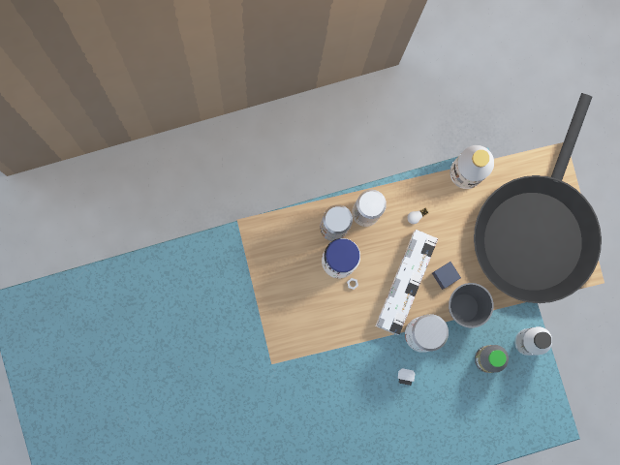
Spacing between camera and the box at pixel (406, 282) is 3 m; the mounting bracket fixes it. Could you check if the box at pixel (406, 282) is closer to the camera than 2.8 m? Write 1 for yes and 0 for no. 0
